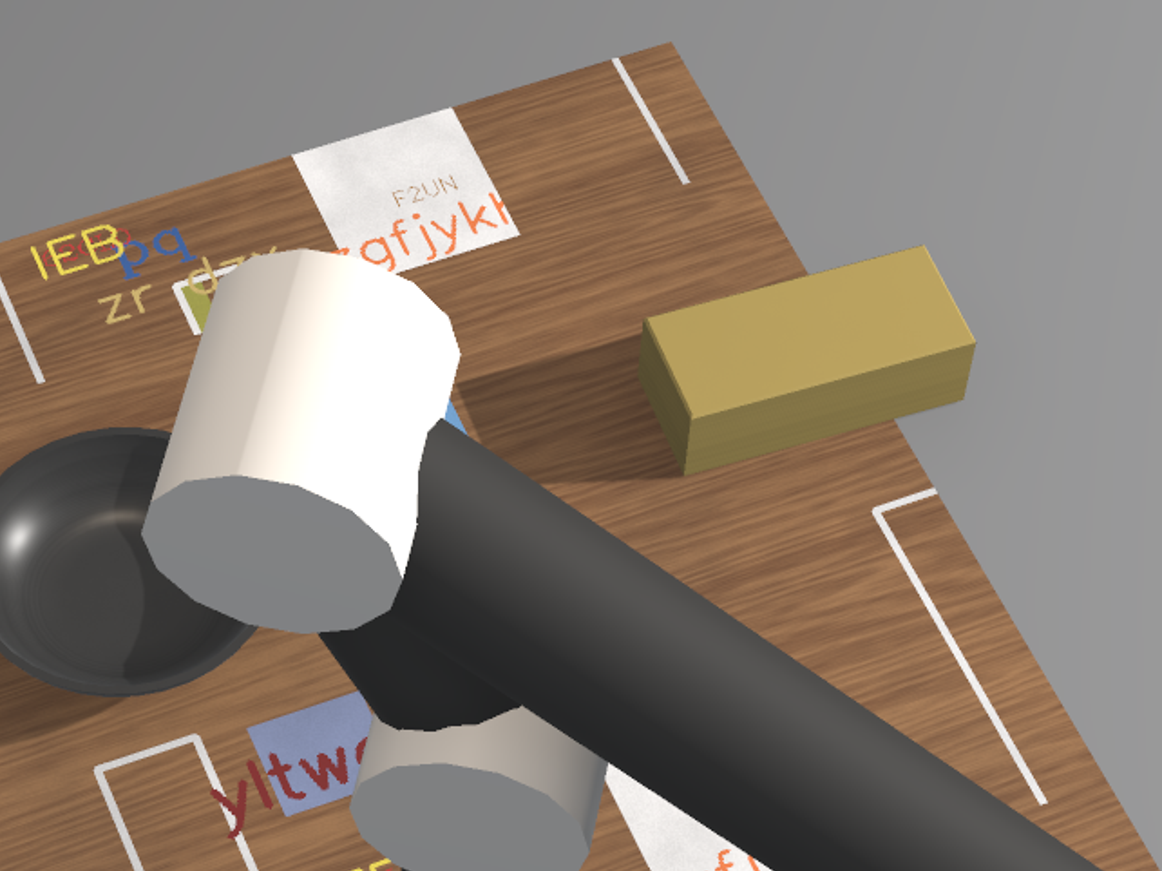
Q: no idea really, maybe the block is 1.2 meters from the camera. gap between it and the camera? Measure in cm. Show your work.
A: Physical size ≈ 10.6 cm
Endpoints: (650, 401), (961, 316)
Apparent size = sqrt((961 - 650)^2 + (401 - 316)^2) = 322 px
Focal length ≈ 3750 px
Depth = focal length * physical size / apparent size = 3750 * 10.6 / 322 = 123.4 cm
